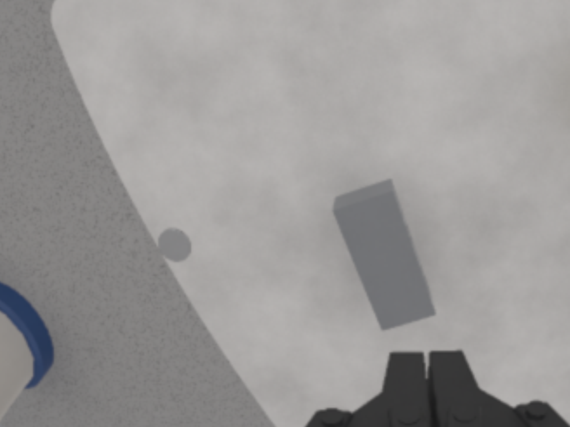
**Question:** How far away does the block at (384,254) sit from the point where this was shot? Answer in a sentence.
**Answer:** The distance from the camera to the block at (384,254) is 0.24 m.

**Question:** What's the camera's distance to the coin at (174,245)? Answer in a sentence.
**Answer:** The camera sees the coin at (174,245) at a depth of 0.29 m.

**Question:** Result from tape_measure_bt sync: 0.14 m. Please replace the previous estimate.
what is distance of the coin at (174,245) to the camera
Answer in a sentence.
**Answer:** The camera is separated from the coin at (174,245) by 0.14 m.

